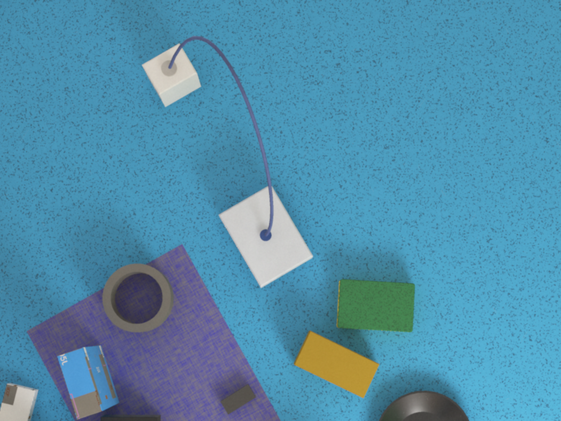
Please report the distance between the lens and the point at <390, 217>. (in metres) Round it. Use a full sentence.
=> Measured from the camera, the point at <390, 217> is 1.8 meters away.
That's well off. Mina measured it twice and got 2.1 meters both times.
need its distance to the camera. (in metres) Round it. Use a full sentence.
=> The point at <390, 217> has a depth from the camera of 2.1 meters.
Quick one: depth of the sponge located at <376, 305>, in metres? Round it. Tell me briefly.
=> The depth at the sponge located at <376, 305> is 2 meters.
